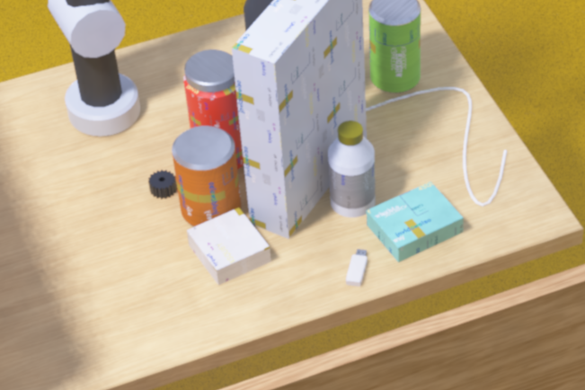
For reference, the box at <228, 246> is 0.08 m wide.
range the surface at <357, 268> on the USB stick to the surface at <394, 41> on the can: 0.34 m
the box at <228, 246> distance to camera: 2.11 m
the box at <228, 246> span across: 0.08 m
